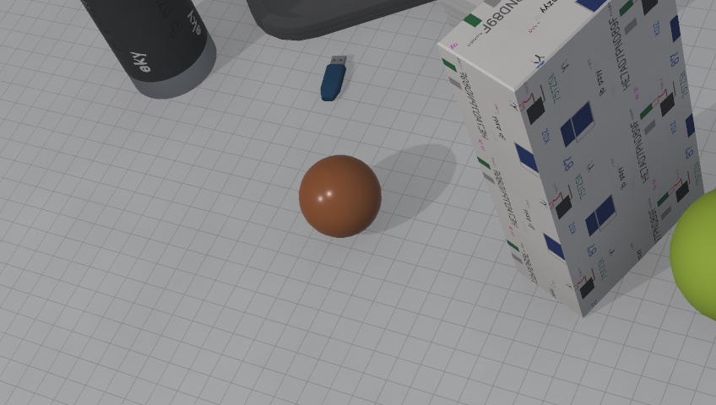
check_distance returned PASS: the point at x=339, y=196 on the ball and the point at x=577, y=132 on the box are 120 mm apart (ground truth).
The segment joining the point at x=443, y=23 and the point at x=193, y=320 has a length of 166 mm.
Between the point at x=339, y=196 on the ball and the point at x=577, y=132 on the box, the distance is 120 mm.
